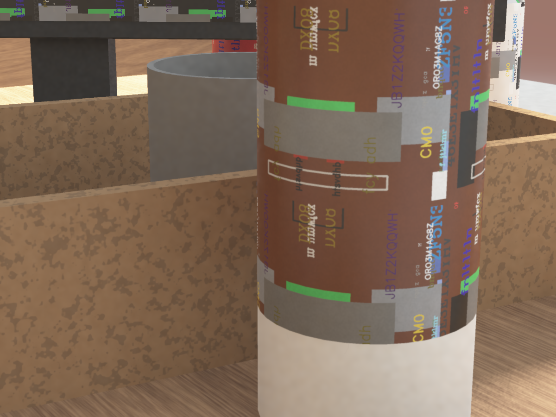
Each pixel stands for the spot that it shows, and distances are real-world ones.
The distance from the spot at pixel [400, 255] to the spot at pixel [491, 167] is 144 millimeters.
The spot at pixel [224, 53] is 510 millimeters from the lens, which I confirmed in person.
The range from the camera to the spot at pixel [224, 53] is 510 millimeters.
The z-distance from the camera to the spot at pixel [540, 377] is 394 millimeters.
